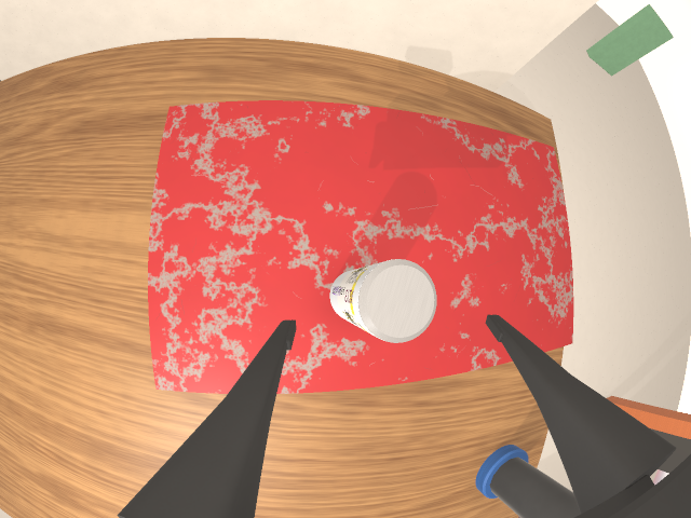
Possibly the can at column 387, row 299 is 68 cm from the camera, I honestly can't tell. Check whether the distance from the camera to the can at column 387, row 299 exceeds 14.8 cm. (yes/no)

Yes.

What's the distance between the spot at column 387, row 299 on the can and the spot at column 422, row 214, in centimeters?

Around 18.6 cm.

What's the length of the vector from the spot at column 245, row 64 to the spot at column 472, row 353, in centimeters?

Around 46.8 cm.

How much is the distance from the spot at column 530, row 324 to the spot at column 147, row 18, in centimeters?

Around 89.8 cm.

